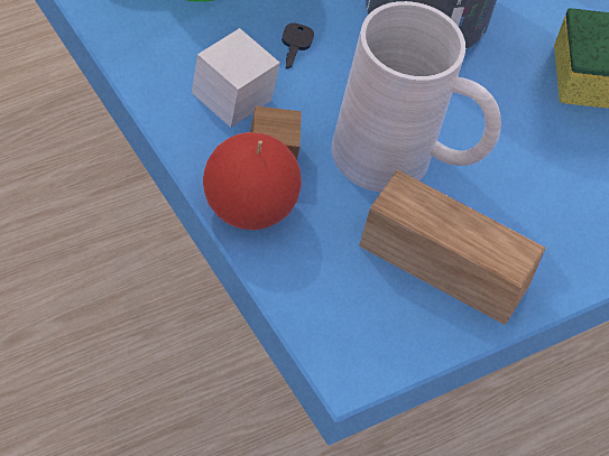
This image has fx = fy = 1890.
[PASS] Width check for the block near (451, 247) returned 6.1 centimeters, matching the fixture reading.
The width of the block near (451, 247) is 6.1 centimeters.
